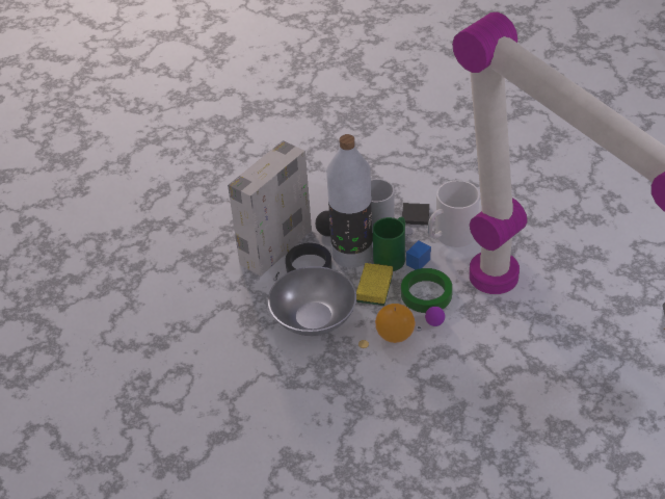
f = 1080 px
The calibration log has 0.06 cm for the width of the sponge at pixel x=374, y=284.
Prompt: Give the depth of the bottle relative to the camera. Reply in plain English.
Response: Its depth is about 2.15m.

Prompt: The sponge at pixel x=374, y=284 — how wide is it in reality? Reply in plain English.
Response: I think there's been a mix-up: it looks like 0.06m, not 0.06 cm.

